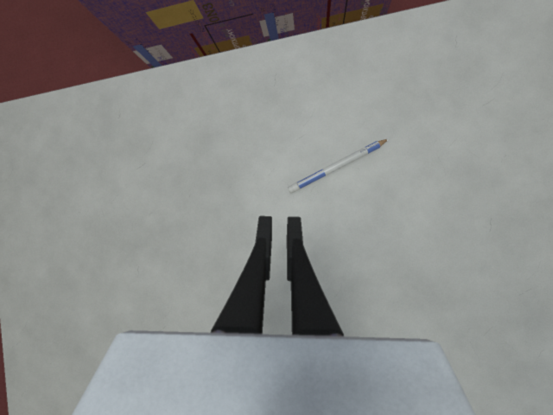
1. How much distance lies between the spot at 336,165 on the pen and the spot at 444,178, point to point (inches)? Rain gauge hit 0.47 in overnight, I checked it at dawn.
4.8 in
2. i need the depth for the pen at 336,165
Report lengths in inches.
12.5 in
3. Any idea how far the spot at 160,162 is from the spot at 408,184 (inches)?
12 in
